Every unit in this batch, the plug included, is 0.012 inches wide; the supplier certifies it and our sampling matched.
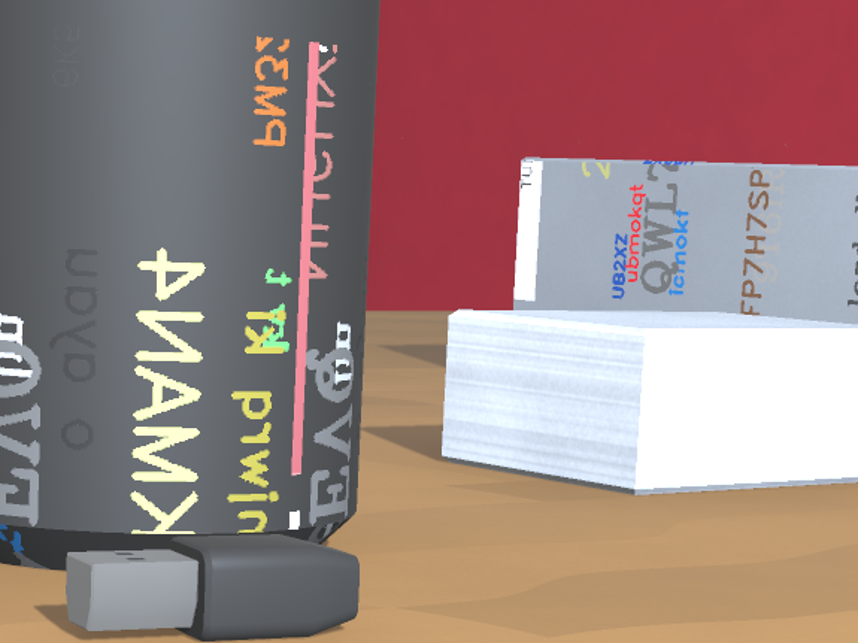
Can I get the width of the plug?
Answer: That 0.012 inches doesn't fit this picture. I'd estimate 0.4 inches.
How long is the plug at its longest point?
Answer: Around 1.3 inches.
